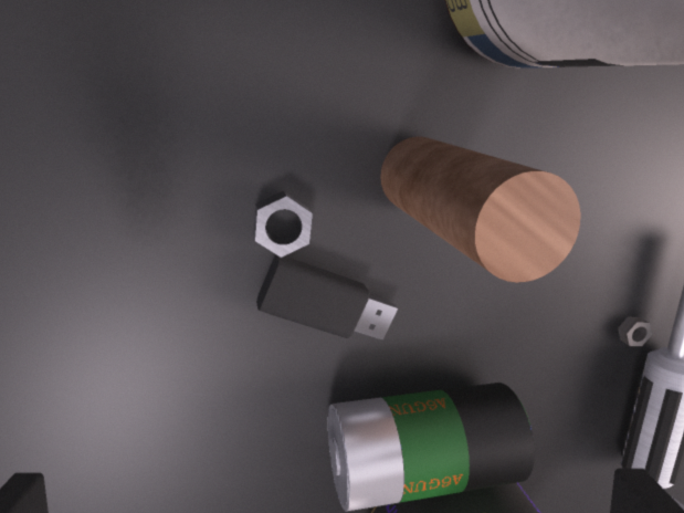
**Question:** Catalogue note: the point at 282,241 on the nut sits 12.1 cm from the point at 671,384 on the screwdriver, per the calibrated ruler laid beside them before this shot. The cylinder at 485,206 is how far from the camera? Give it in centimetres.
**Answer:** 8.5 cm

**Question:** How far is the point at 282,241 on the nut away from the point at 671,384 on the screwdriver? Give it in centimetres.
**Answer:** 12.1 cm

